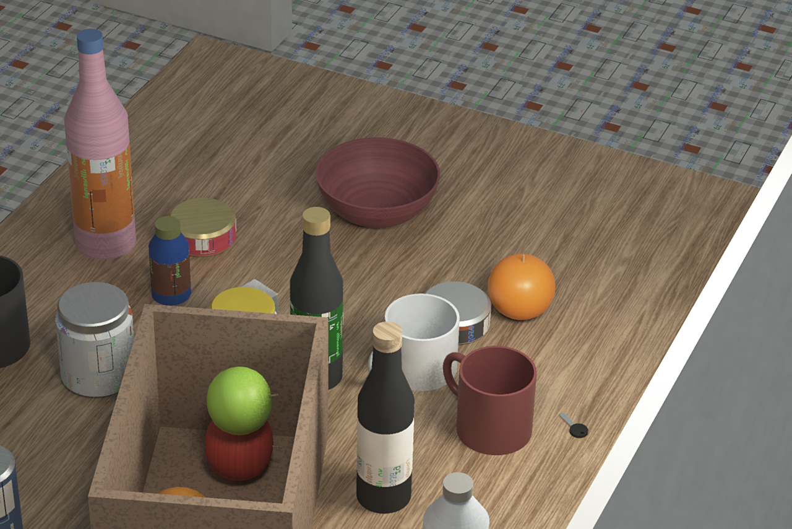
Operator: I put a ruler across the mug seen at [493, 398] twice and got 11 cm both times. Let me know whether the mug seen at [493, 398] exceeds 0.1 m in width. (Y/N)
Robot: Y
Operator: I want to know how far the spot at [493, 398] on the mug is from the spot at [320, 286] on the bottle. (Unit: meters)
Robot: 0.29
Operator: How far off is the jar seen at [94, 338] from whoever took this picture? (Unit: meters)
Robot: 2.97
